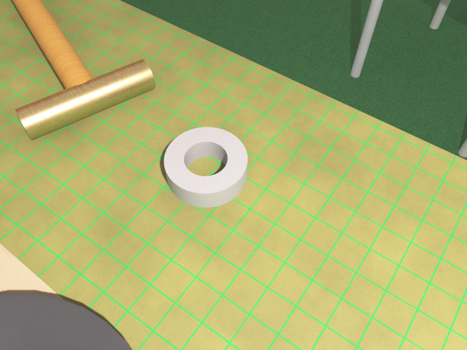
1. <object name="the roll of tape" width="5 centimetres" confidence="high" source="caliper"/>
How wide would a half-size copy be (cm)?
2.5 centimeters
